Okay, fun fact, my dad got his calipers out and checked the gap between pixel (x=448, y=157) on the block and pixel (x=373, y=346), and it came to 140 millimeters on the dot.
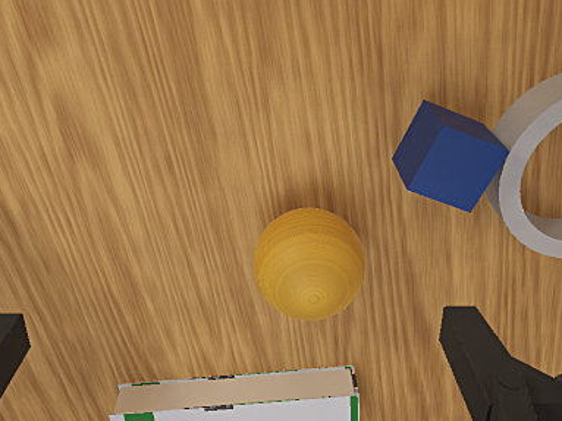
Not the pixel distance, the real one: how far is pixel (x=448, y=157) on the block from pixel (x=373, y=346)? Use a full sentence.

The distance from pixel (x=448, y=157) on the block to pixel (x=373, y=346) is 140 millimeters.

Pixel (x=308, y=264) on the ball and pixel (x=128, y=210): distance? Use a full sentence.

Measured point to point, pixel (x=308, y=264) on the ball and pixel (x=128, y=210) are 98 millimeters apart.

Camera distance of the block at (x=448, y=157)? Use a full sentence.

The block at (x=448, y=157) is at a depth of 230 millimeters.

